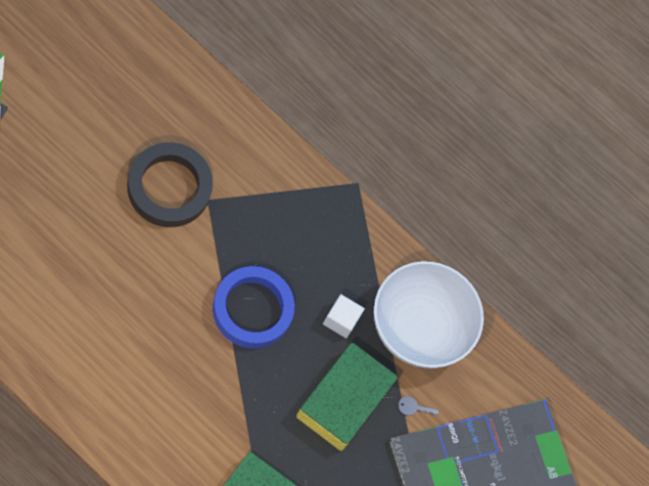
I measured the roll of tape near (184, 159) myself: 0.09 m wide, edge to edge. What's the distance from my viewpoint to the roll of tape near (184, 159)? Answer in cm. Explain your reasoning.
Real span = 9.0 cm (given)
Opposite edges: (129, 171), (209, 198)
Apparent span = √((209 − 129)² + (198 − 171)²) = 84 px
Focal length ≈ 2110 px
Distance from the camera = focal length × real span / apparent span = 2110 × 9.0 / 84 = 226.1 cm
